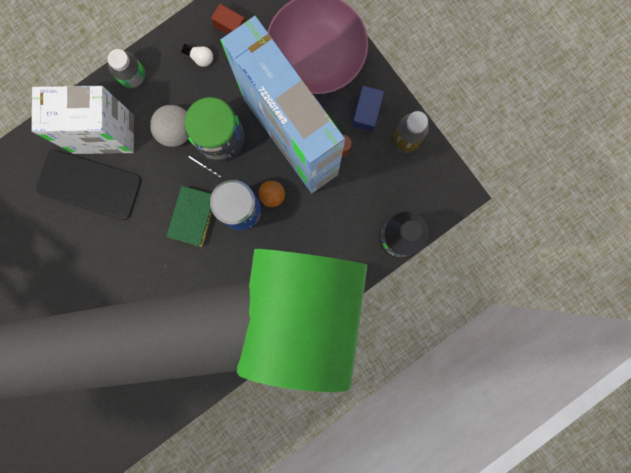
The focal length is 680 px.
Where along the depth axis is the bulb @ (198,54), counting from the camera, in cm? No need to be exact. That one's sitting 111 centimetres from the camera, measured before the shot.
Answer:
111
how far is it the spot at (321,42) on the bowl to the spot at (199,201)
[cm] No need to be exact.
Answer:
34
